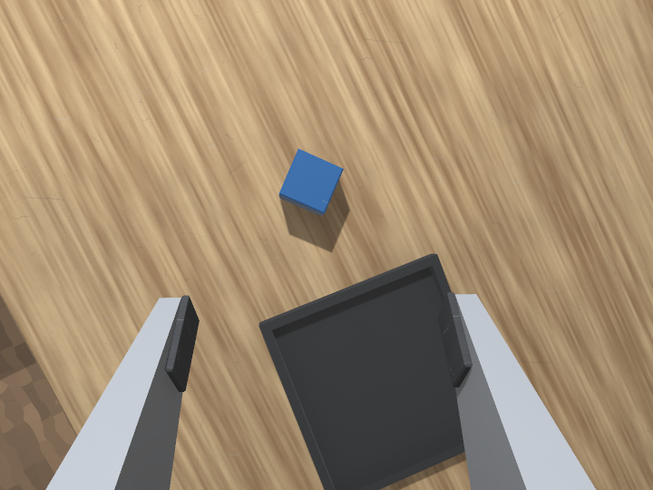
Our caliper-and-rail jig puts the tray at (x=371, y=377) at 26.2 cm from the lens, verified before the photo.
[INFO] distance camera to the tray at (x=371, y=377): 26.2 cm
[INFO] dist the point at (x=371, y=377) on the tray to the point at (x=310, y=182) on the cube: 12.2 cm
